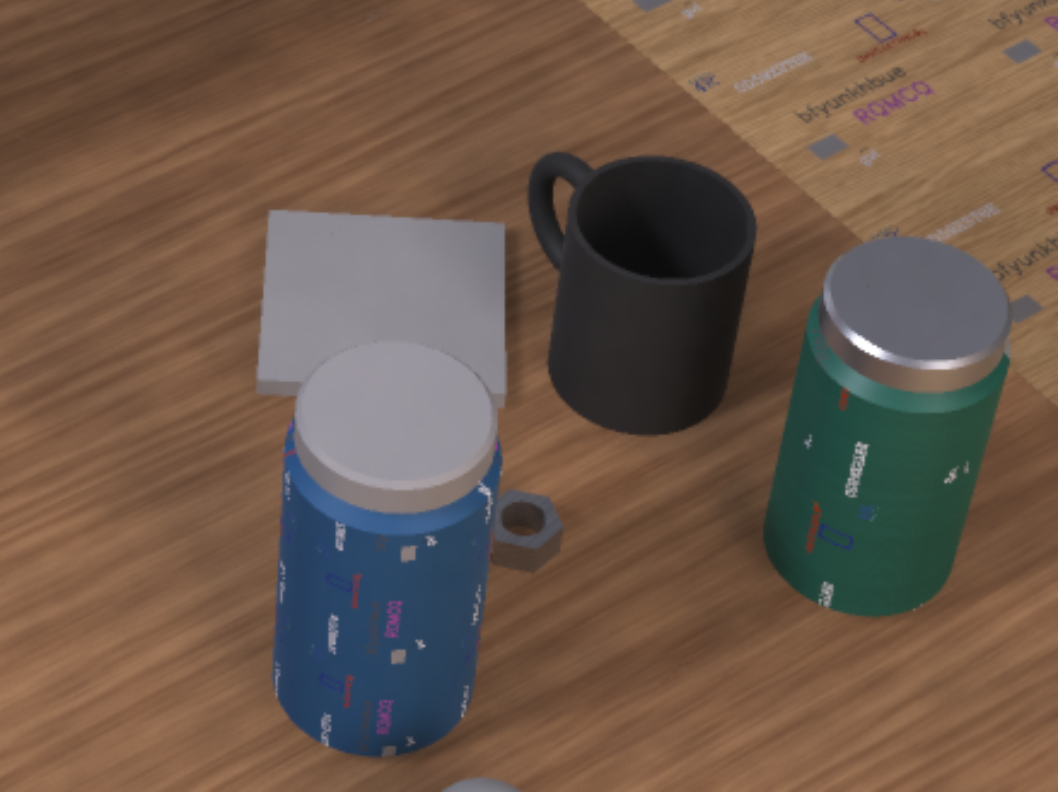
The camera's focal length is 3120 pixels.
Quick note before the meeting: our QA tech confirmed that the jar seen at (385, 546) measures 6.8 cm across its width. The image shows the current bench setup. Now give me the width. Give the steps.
True size ≈ 6.8 cm, as given
So the width is 6.8 cm.
